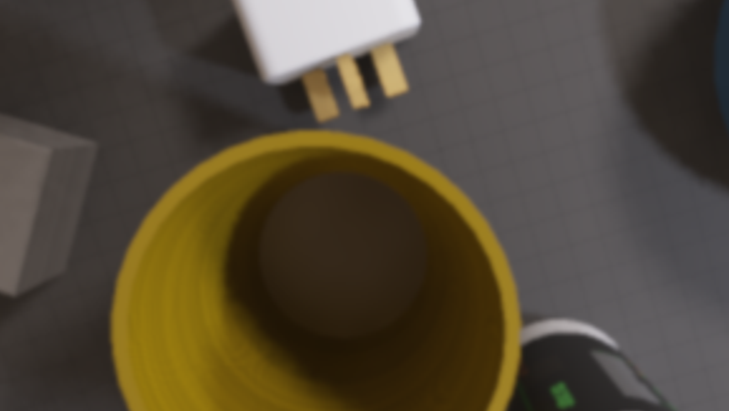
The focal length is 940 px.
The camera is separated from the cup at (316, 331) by 12 in.
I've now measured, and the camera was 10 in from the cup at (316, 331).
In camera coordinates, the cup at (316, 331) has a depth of 10 in.
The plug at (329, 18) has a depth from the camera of 9 in.
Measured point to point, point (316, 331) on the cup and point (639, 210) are 4 in apart.
